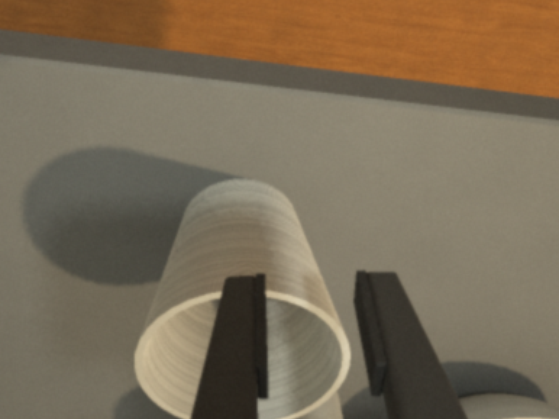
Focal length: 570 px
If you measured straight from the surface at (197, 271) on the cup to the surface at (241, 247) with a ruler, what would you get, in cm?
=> From the surface at (197, 271) on the cup to the surface at (241, 247) it is 1.9 cm.
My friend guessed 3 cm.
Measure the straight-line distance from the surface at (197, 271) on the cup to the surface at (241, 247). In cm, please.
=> Going straight from the surface at (197, 271) on the cup to the surface at (241, 247) covers 1.9 cm.
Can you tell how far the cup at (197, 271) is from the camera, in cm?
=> The camera sees the cup at (197, 271) at a depth of 20.9 cm.
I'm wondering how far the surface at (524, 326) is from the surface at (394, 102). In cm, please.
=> The segment joining the surface at (394, 102) and the surface at (524, 326) has a length of 17.8 cm.
